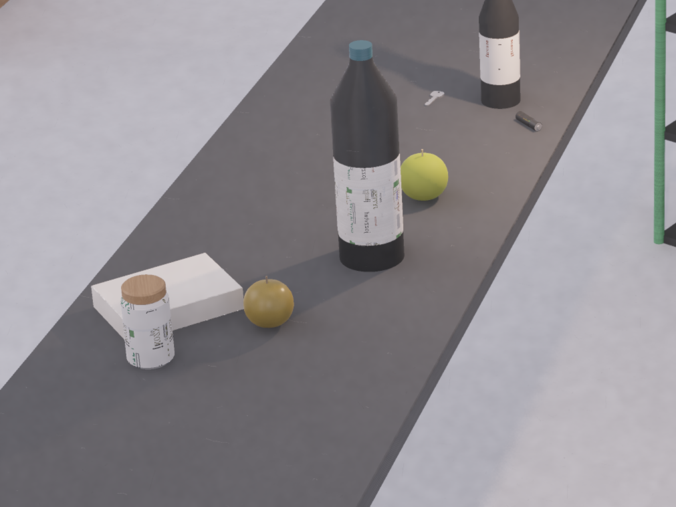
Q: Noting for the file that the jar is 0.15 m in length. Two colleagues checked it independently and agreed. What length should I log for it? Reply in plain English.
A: 0.15 m, going by the figure you gave.
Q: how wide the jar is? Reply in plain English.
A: 0.07 m
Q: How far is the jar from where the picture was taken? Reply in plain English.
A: It's 3.89 m away.
